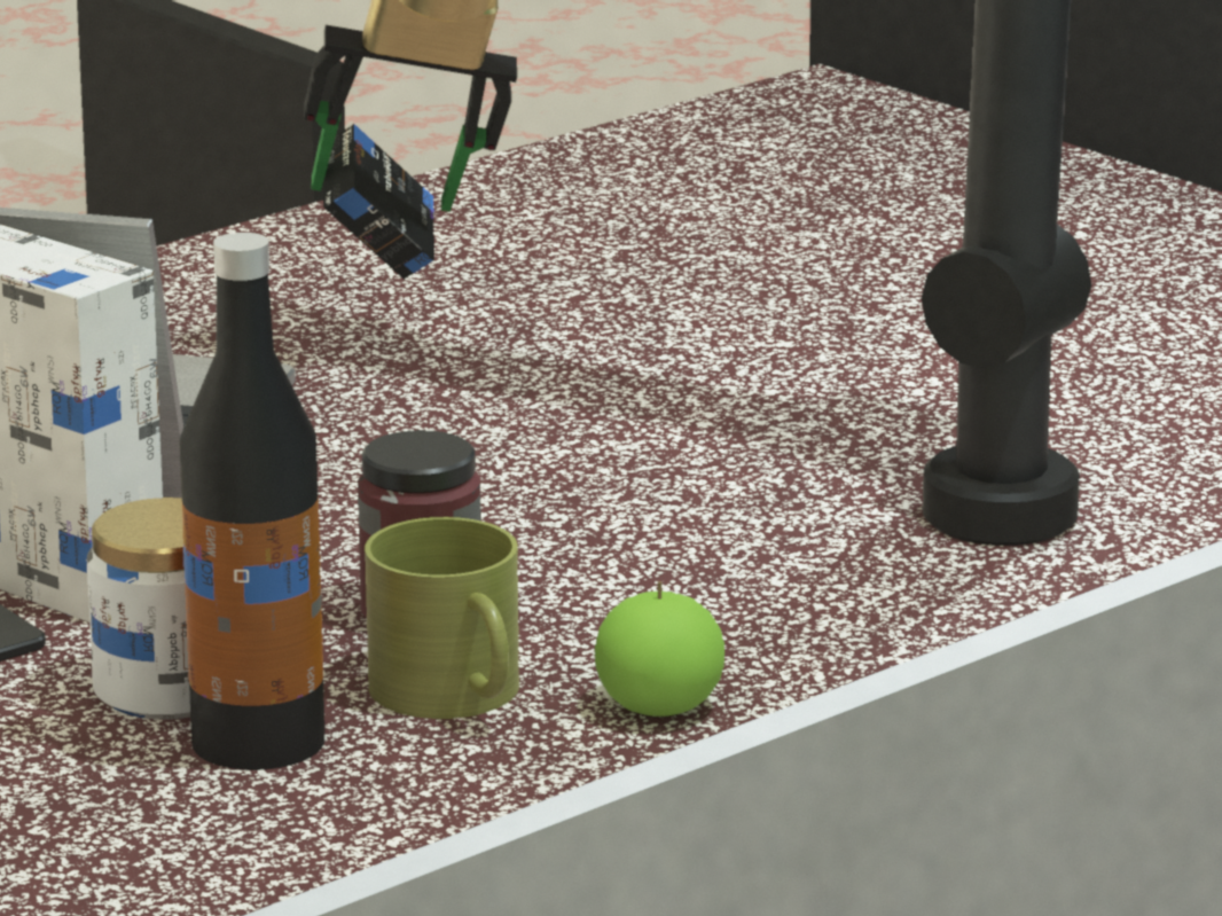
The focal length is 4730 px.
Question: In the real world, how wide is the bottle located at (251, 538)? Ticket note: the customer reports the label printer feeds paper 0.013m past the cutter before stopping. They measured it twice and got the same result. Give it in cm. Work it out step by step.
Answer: Depth ≈ 261.4 cm
Edge pixels: (182, 504), (318, 498)
Size in pixels = √((318 - 182)² + (504 - 498)²) = 136 px
Real size = depth · size in pixels / focal length = 261.4 · 136 / 4730 = 7.5 cm
